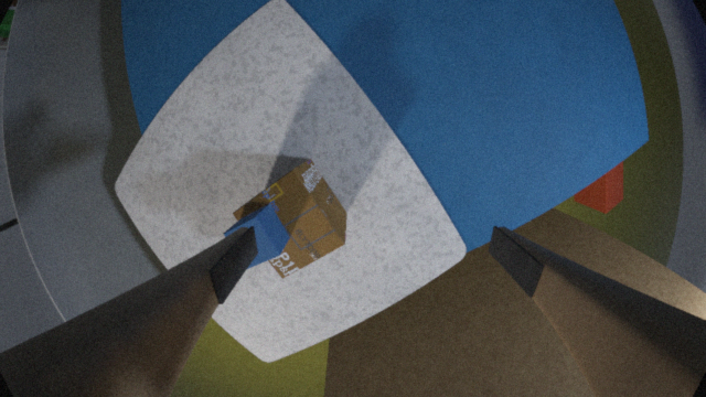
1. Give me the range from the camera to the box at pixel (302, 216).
0.207 m
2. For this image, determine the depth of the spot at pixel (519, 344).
0.418 m
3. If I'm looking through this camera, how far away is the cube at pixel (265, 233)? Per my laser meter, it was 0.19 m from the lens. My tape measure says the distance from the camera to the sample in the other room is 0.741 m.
0.19 m
